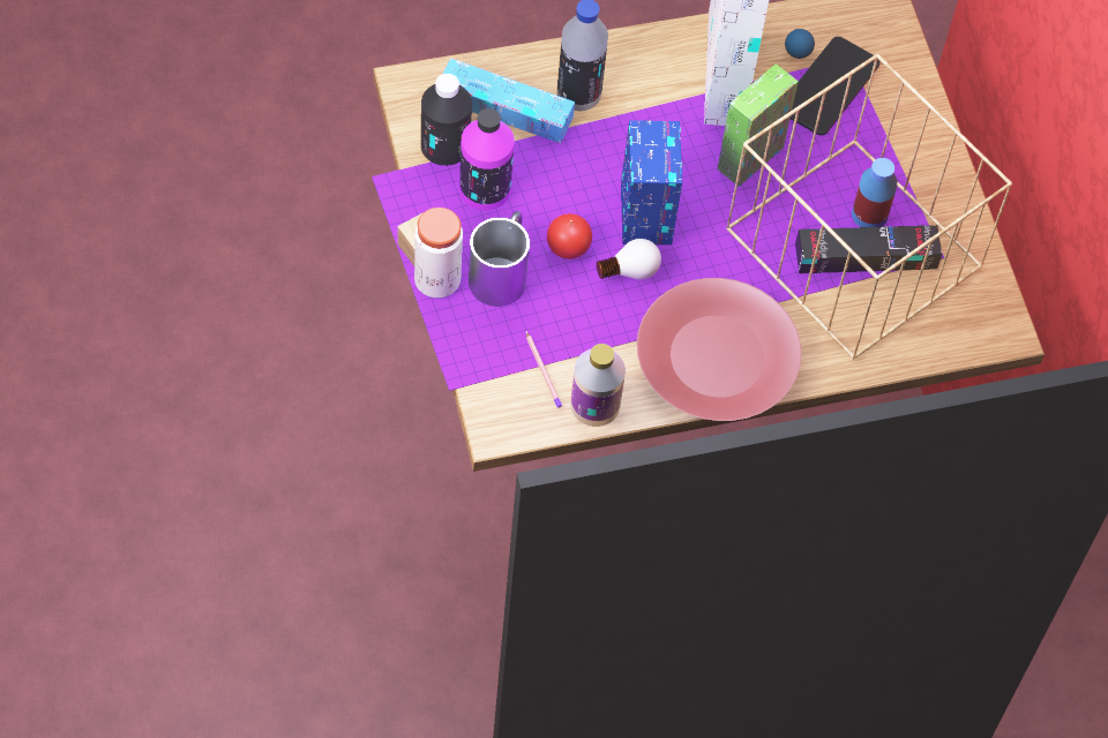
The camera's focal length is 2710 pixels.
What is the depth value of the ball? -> 3.74 m
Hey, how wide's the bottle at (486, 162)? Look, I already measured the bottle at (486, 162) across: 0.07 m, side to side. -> 0.07 m
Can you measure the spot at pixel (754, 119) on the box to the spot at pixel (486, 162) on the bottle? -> 0.37 m
